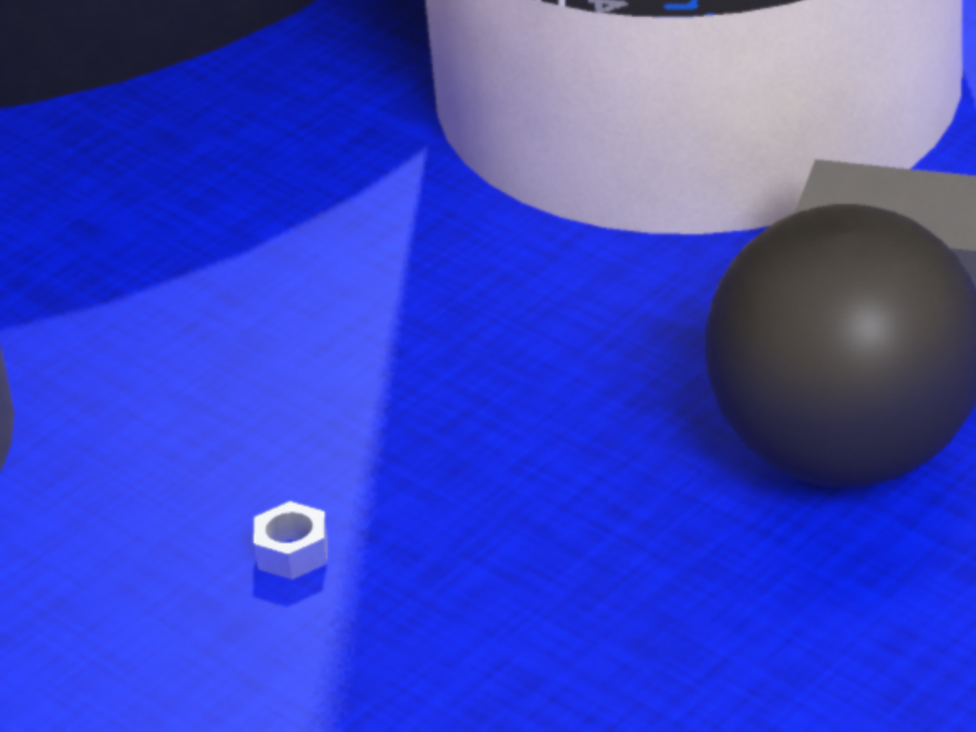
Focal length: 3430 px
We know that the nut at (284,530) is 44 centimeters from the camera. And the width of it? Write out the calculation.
Depth = 44.0 cm (from the question)
Endpoints: (254, 540), (326, 540)
Size in pixels = 326 − 254 = 72 px
True size = depth × size in pixels / focal length = 44.0 × 72 / 3430 = 0.9 cm
